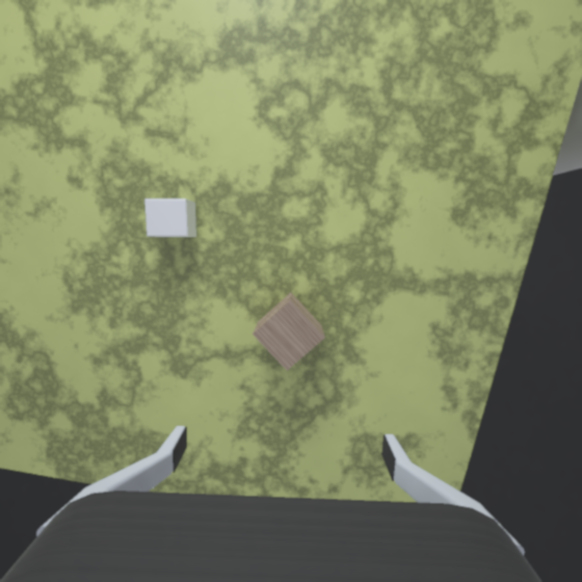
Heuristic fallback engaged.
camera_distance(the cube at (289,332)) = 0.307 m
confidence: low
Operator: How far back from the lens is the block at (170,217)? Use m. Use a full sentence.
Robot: In camera coordinates, the block at (170,217) has a depth of 0.266 m.
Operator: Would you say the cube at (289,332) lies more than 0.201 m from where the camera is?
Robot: yes
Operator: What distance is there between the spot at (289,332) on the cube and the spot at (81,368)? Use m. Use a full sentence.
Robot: The vector from the spot at (289,332) on the cube to the spot at (81,368) has a length of 0.199 m.
